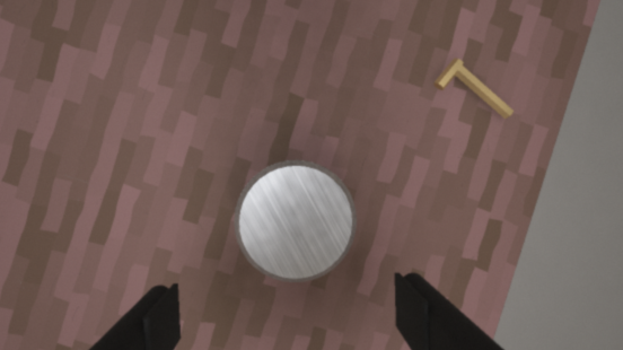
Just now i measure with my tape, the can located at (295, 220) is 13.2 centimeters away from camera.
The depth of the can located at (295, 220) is 13.2 centimeters.
